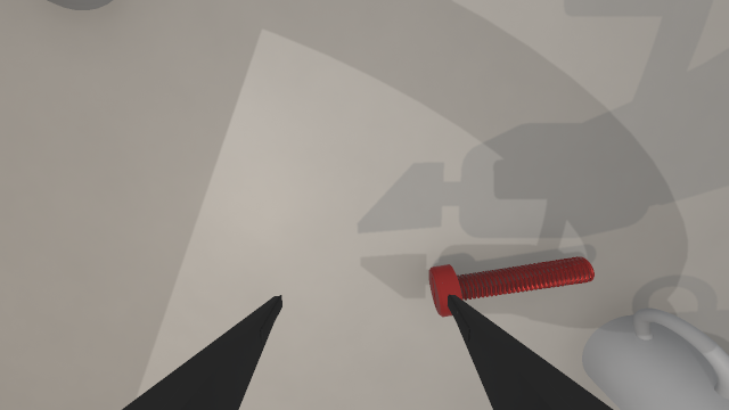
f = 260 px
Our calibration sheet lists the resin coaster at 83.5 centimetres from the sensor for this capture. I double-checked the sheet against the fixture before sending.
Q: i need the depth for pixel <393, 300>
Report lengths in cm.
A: Roughly 23.1 centimetres
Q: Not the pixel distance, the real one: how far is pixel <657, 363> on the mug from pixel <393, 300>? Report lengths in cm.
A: Roughly 19.5 centimetres
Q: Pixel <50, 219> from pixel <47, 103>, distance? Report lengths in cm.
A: Roughly 9.3 centimetres
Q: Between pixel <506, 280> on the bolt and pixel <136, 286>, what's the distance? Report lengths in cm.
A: Roughly 31 centimetres
